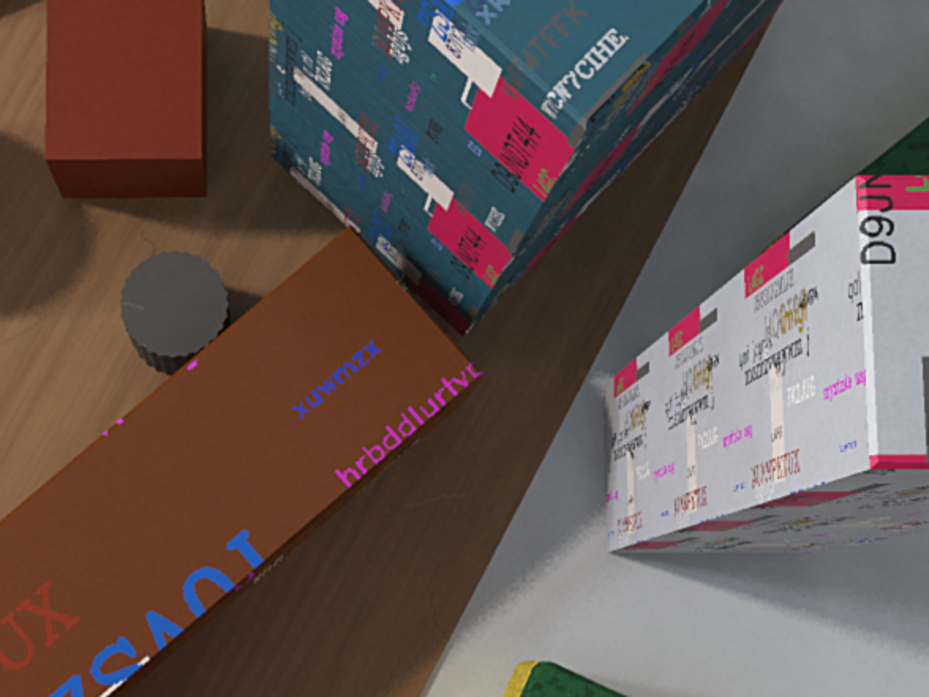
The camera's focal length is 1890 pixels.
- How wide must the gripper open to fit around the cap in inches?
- 0.9 in
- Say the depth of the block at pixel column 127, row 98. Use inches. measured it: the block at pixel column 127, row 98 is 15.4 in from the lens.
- 15.4 in
